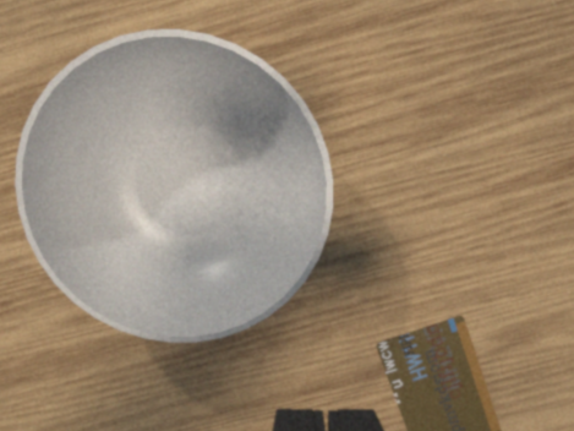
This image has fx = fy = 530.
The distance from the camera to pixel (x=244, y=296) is 279 millimetres.
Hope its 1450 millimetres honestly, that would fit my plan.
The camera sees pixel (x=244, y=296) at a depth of 279 millimetres.
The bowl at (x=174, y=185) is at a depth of 291 millimetres.
